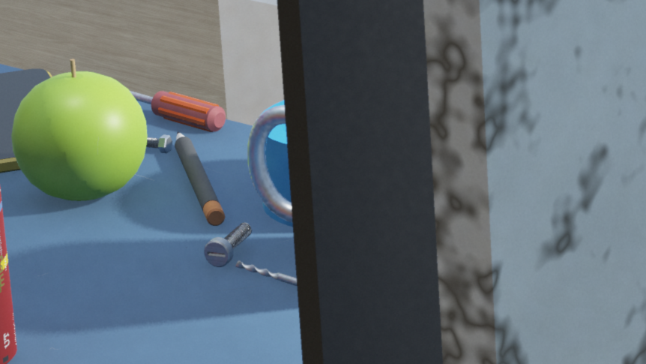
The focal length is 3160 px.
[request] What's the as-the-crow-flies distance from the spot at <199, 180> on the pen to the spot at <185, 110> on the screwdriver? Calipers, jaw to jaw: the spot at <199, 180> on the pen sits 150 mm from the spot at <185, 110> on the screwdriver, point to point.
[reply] It comes to 150 mm.
